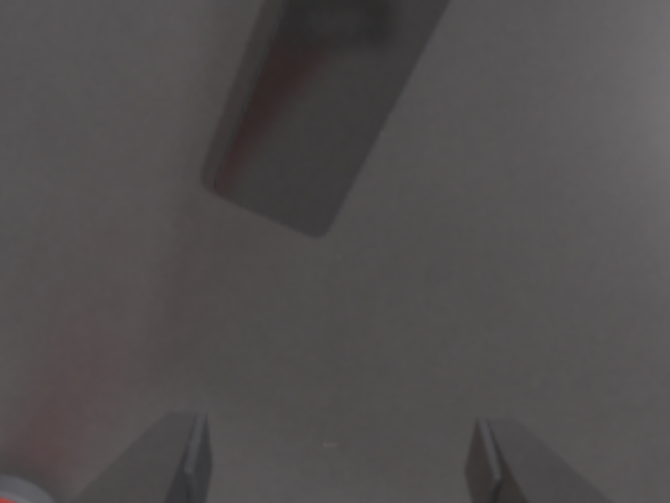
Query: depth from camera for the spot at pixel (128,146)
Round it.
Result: Maybe 37 centimetres.
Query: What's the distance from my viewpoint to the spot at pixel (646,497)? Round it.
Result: 52 centimetres from the camera.
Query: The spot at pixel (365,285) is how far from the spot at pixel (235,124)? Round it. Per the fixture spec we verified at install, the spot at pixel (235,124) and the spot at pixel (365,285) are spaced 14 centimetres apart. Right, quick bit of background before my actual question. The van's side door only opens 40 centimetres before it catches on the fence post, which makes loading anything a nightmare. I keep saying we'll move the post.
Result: I get 14 centimetres.
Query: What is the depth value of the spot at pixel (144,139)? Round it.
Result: It's 38 centimetres away.
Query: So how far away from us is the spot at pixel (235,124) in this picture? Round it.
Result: The depth is 37 centimetres.
